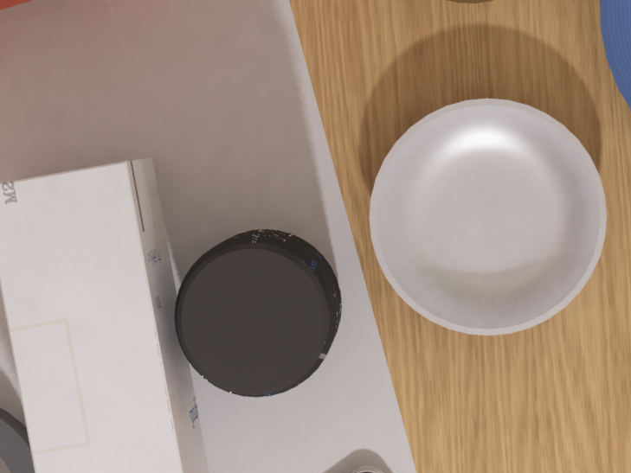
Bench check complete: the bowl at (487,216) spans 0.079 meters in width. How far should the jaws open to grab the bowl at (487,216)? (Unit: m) 0.079 meters.
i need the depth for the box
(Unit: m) 0.805 meters.
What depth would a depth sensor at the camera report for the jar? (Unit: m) 0.811 meters.
